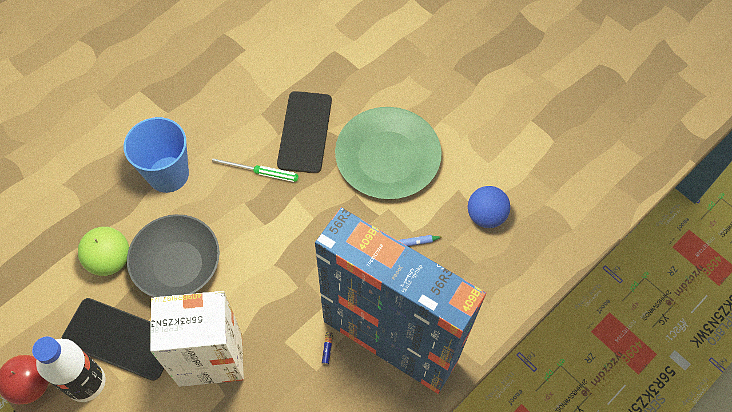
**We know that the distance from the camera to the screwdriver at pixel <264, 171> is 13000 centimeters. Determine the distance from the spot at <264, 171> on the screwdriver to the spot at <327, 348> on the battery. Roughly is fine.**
30 centimeters

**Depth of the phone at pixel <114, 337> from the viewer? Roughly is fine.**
113 centimeters

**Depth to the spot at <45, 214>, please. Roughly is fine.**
122 centimeters

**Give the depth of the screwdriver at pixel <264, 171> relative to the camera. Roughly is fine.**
About 124 centimeters, going by the photo. Is 13000 centimeters a typo?

